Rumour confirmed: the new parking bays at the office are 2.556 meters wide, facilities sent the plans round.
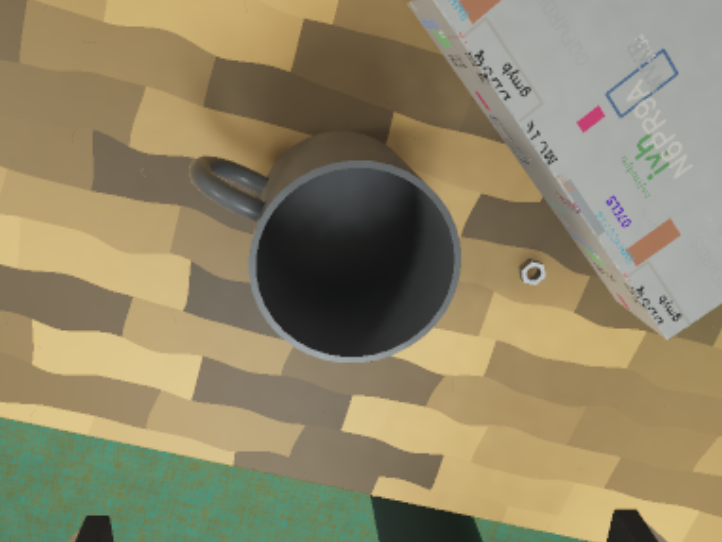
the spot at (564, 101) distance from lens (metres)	0.305
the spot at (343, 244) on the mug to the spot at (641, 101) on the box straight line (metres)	0.162
